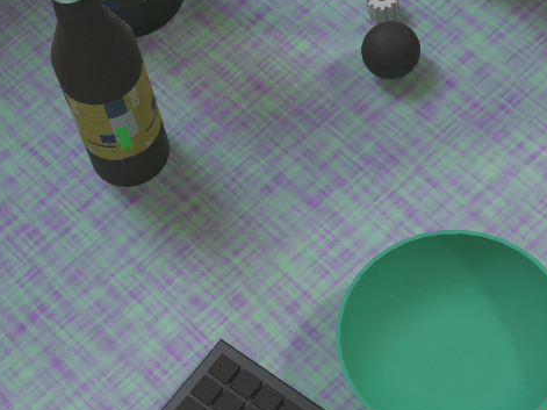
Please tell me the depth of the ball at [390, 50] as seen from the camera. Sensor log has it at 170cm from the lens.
170cm.
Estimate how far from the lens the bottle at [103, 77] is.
Roughly 155.7cm.
